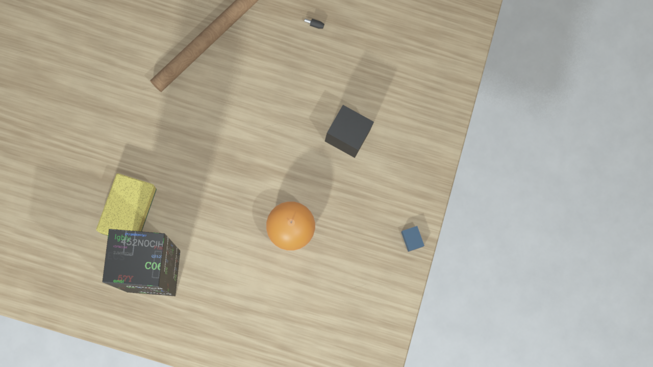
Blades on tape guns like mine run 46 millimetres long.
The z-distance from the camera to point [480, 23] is 1420 millimetres.
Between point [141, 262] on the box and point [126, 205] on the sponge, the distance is 202 millimetres.
